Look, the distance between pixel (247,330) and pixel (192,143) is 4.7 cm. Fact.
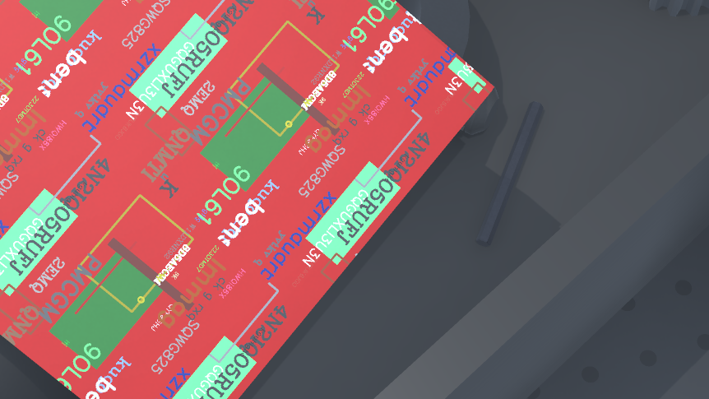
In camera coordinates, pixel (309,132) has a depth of 36.8 cm.
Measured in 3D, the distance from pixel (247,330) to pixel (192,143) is 4.7 cm.
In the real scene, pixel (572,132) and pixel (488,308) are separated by 11.7 cm, point to point.
